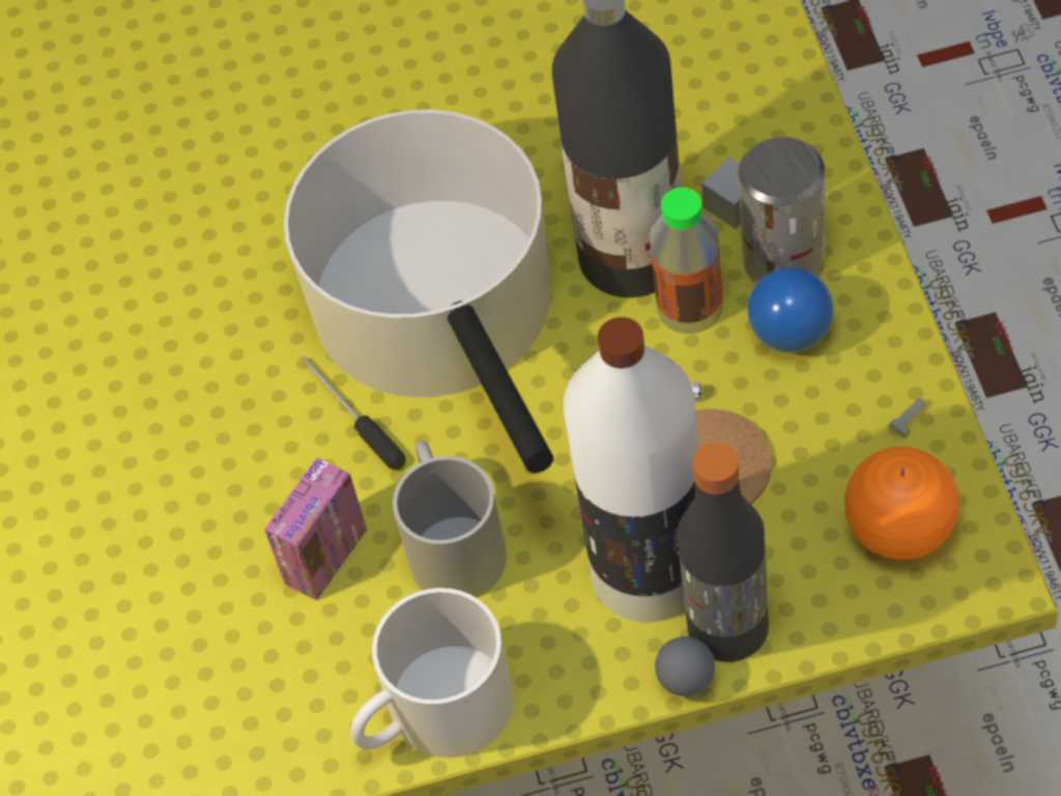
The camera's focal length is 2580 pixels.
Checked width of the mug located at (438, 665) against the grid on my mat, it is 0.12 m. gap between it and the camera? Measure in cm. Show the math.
Physical size = 12.0 cm (from the question)
Edge pixels: (376, 666), (510, 679)
Size in pixels = sqrt((510 - 376)**2 + (679 - 666)**2) = 135 px
Depth = focal length * physical size / size in pixels = 2580 * 12.0 / 135 = 229.3 cm
